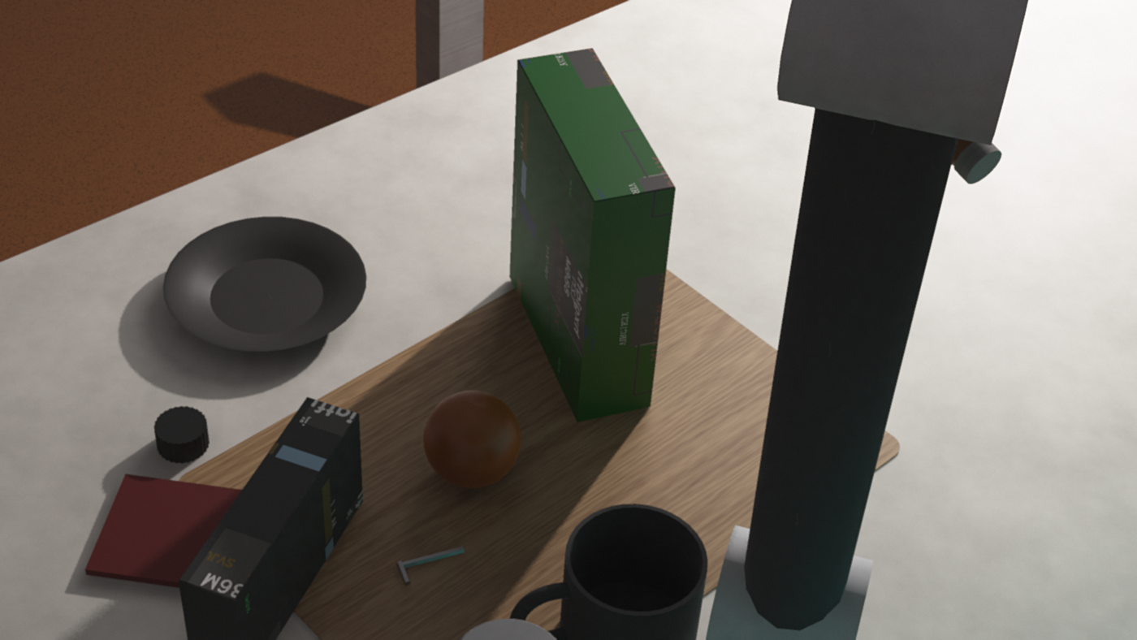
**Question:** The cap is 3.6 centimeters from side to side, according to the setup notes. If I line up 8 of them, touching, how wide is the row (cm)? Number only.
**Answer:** 28.8

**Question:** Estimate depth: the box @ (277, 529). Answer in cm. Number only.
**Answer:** 110.7

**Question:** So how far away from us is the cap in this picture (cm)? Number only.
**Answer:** 125.5

